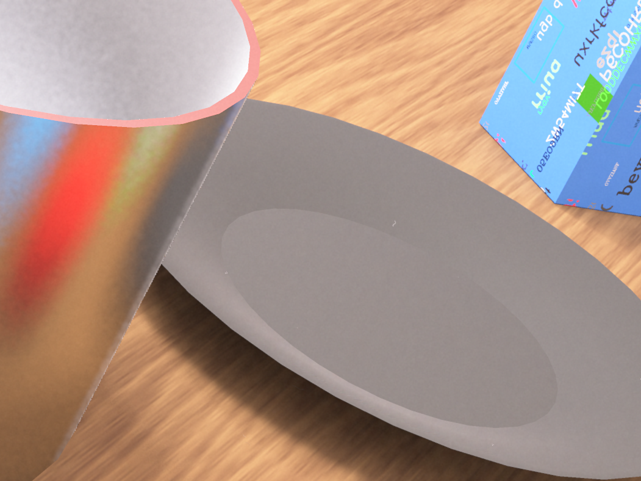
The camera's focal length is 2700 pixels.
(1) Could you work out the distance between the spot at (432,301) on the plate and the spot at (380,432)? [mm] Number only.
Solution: 96
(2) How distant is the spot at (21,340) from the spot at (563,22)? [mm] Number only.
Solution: 434
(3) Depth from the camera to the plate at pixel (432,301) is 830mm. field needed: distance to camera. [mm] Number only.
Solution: 830
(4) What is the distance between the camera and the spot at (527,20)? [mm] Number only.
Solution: 1123
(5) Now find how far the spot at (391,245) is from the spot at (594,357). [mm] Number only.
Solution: 74
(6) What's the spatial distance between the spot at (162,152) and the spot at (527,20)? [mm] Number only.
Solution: 548
